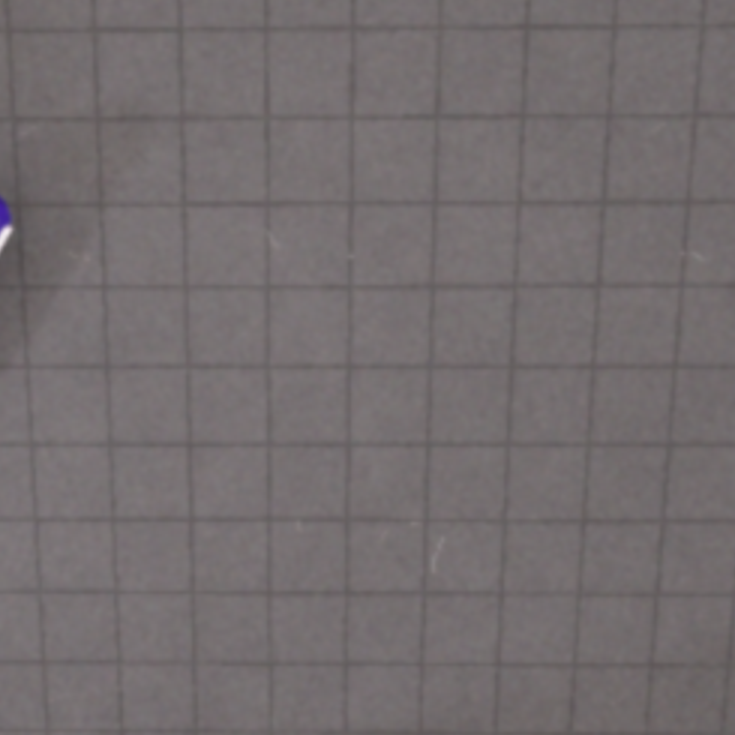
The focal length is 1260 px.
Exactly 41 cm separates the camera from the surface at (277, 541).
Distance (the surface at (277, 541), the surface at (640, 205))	15.5 cm
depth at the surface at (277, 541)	41 cm
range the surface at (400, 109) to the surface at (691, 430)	13.7 cm
